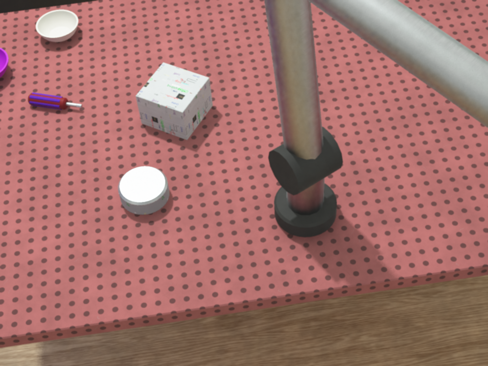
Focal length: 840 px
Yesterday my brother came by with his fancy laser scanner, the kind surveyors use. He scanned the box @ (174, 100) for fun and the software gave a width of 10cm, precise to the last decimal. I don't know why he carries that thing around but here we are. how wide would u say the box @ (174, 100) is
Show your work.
True span ≈ 10.0 cm, as given
There's nothing to calculate: the width is 10.0 cm.
